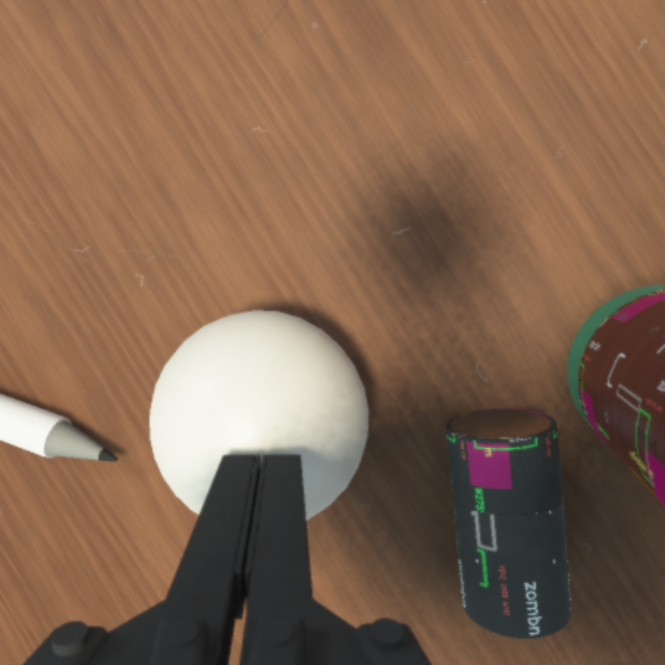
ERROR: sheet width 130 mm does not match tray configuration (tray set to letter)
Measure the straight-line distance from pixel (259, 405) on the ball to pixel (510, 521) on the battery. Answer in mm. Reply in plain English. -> Roughly 82 mm.
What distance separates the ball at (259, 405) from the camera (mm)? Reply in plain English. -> 140 mm from the camera.
